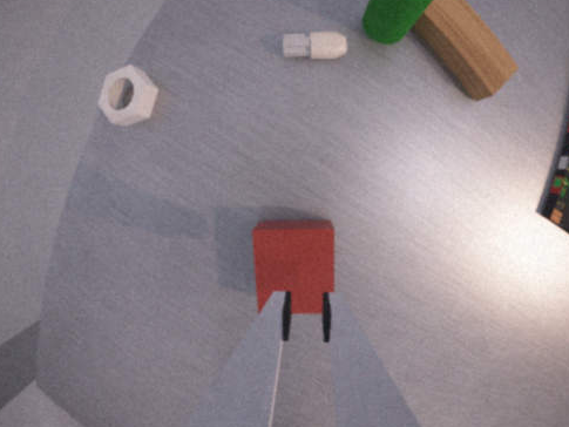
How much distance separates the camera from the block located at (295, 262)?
15.6 centimetres
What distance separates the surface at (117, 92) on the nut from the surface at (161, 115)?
3.5 centimetres
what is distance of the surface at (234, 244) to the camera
17.9 centimetres
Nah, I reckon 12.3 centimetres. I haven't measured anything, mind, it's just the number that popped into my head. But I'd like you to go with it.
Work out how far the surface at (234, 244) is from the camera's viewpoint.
17.9 centimetres
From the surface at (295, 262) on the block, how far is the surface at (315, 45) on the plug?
11.7 centimetres
